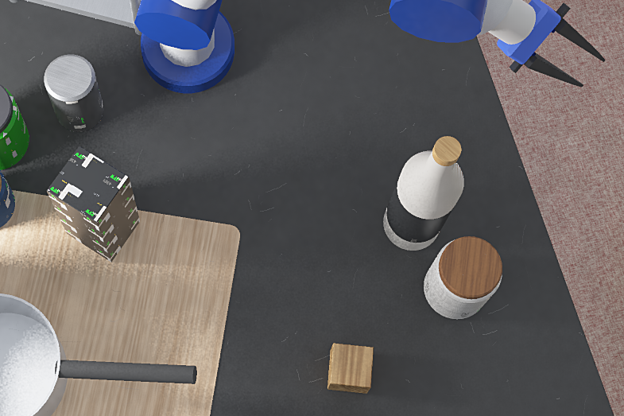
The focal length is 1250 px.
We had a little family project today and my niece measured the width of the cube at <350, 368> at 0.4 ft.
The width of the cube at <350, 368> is 0.4 ft.
